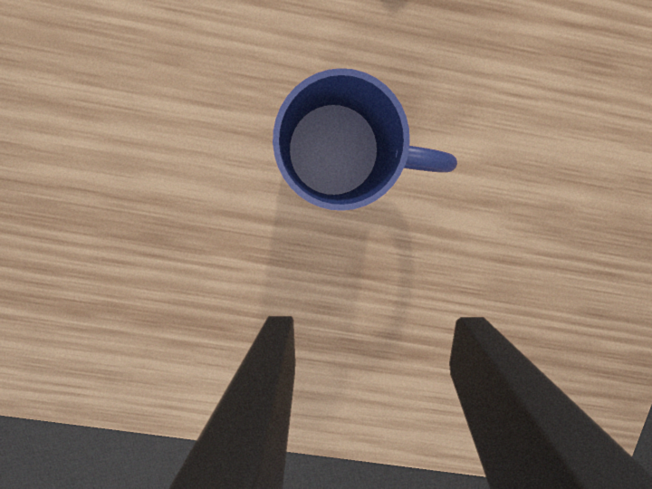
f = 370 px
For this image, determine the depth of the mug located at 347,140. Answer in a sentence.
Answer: The mug located at 347,140 has a depth from the camera of 255 millimetres.
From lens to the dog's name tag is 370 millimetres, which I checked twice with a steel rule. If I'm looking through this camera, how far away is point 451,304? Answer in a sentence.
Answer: The distance between the lens and point 451,304 is 285 millimetres.
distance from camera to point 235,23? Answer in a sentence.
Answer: Point 235,23 is at a depth of 242 millimetres.
